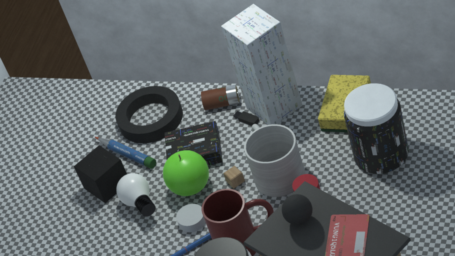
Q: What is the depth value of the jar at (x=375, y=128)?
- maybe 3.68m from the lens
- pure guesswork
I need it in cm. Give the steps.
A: Physical size ≈ 14.3 cm
Endpoints: (366, 84), (386, 172)
Size in pixels = √((386 - 366)² + (172 - 84)²) = 90 px
Focal length ≈ 1270 px
Distance = focal length × physical size / size in pixels = 1270 × 14.3 / 90 = 201.8 cm
